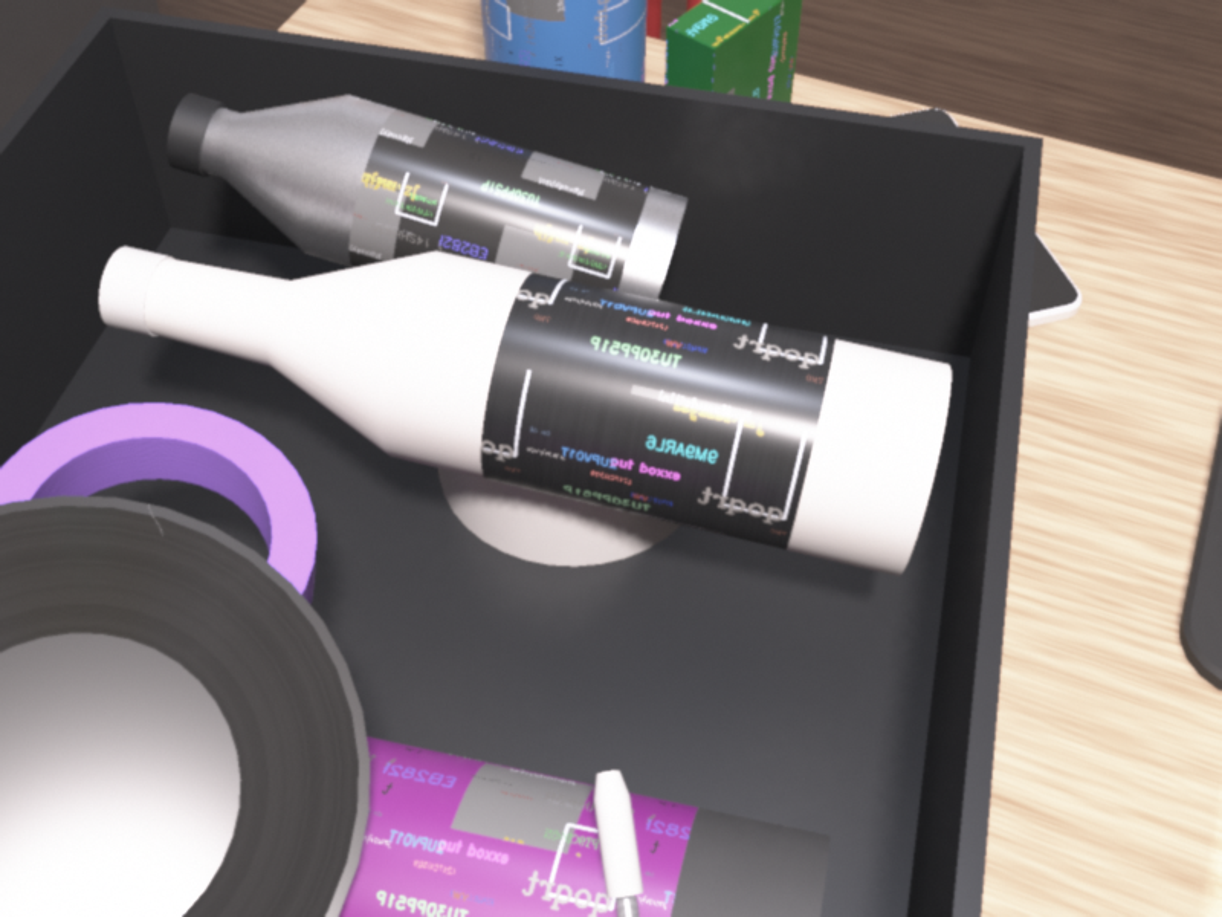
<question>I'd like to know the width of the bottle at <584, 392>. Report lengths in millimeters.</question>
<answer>74 mm</answer>
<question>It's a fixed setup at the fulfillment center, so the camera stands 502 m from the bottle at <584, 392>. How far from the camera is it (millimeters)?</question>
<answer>It looks closer to 502 mm, so I'd double-check that 502 m.</answer>
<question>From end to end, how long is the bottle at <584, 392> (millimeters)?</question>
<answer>301 mm</answer>
